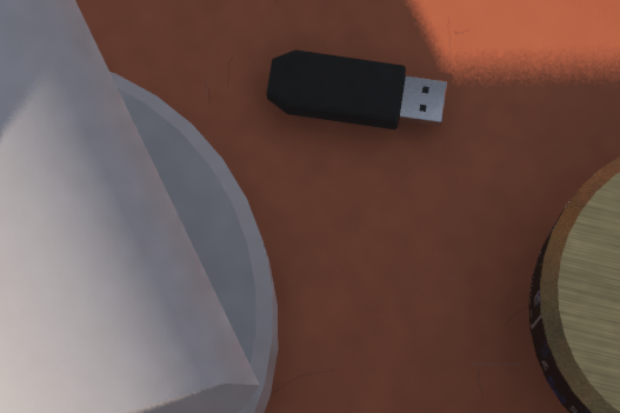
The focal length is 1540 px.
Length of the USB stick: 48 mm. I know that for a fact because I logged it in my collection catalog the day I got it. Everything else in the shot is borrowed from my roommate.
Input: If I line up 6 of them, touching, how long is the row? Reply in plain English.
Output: That would be 288 mm.
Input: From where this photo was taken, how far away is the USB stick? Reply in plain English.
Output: The camera depth at the USB stick is 417 mm.
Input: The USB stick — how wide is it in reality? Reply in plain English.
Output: The width across the USB stick works out to 17 mm.
